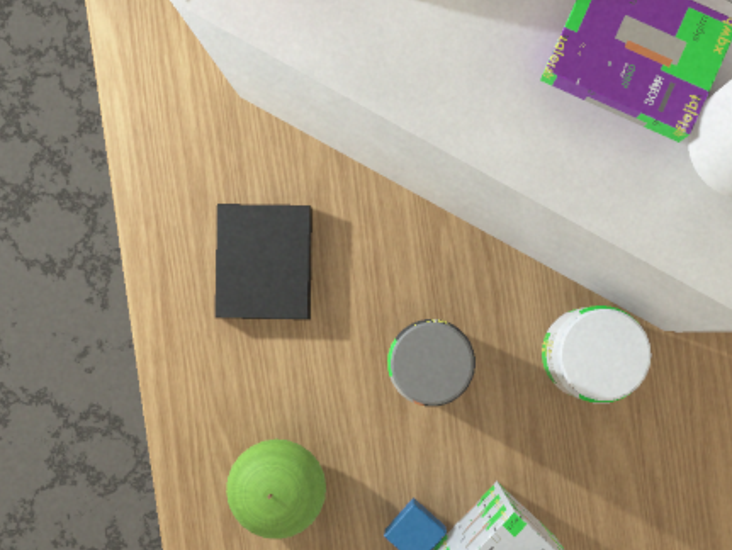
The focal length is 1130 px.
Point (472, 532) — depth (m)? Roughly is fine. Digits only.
0.84
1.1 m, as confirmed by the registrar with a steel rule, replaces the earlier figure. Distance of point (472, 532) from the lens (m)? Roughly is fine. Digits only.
1.1
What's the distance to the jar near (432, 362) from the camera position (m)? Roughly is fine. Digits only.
1.04
